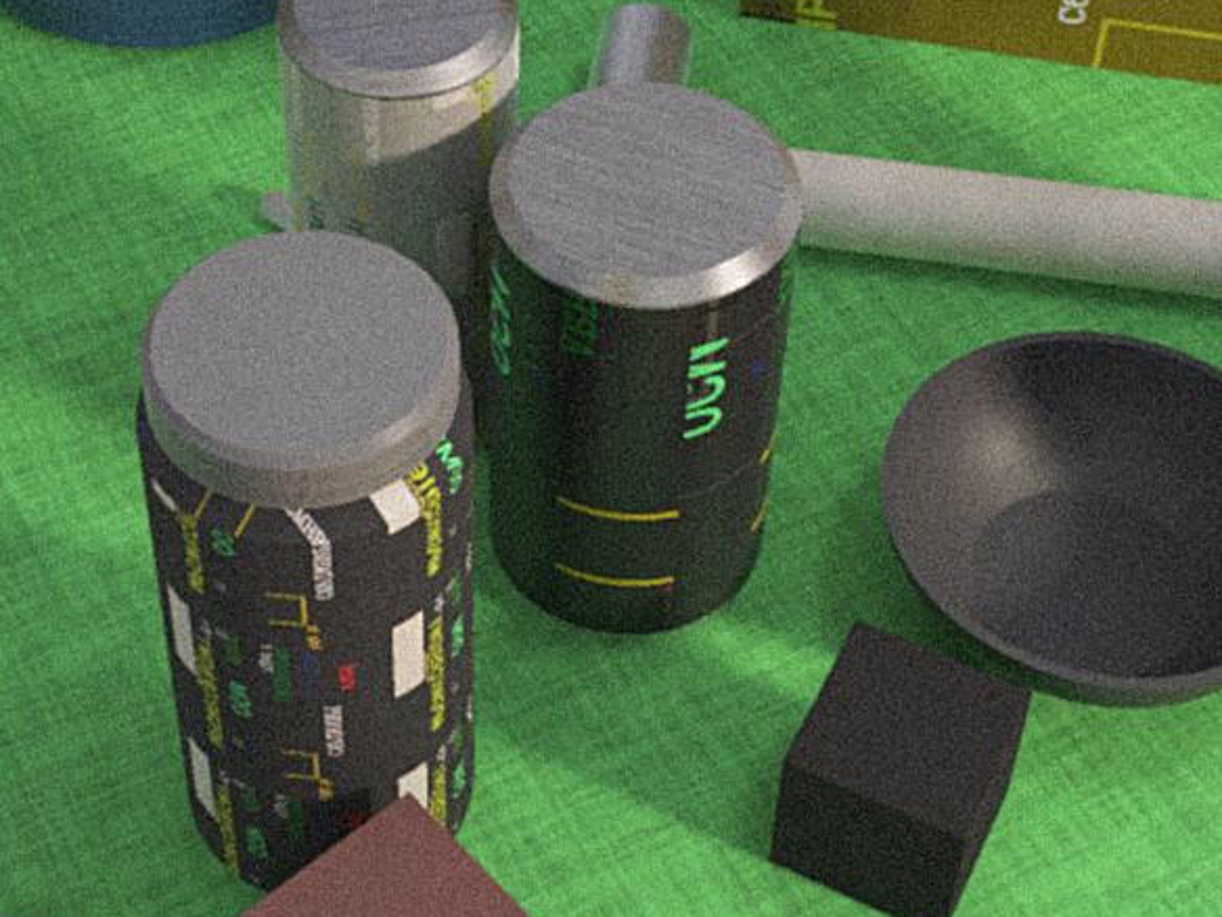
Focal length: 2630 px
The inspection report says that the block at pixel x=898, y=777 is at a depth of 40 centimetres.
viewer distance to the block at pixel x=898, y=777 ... 40 centimetres
